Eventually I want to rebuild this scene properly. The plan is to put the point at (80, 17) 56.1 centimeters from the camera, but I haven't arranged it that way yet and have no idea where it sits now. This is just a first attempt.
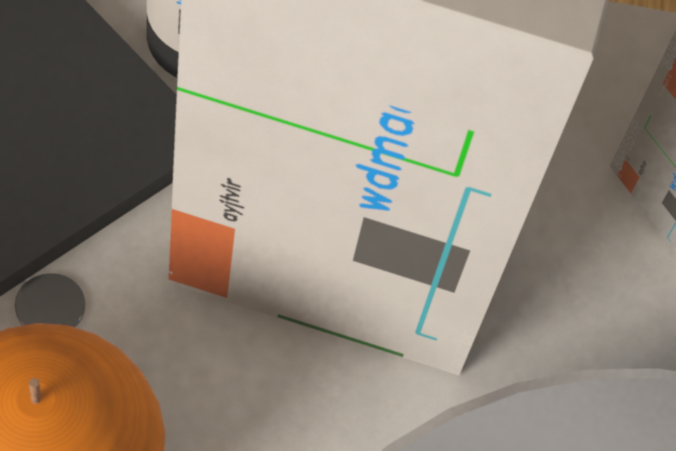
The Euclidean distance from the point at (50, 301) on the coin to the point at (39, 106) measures 6.8 centimeters.
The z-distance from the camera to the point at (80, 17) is 52.7 centimeters.
